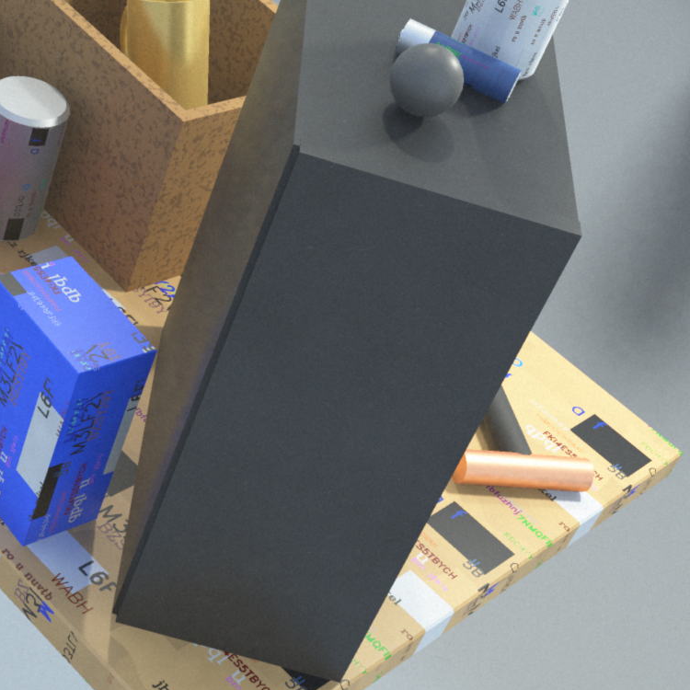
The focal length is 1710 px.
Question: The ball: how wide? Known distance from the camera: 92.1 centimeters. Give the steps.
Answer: Distance ≈ 92.1 cm (given)
Edges: (390, 80), (463, 80)
Size in pixels = 463 − 390 = 73 px
Actual size = distance × size in pixels / focal length = 92.1 × 73 / 1710 = 3.9 cm
